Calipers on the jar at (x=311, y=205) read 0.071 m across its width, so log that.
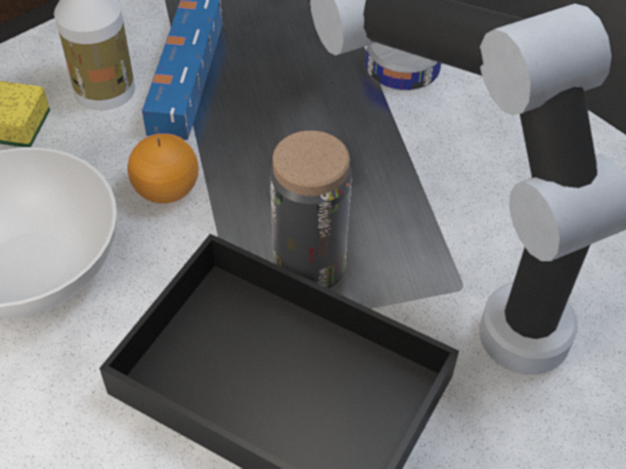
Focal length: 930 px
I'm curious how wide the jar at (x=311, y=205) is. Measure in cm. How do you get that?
Real size ≈ 7.1 cm (as stated)
There's nothing to calculate: the width is 7.1 cm.
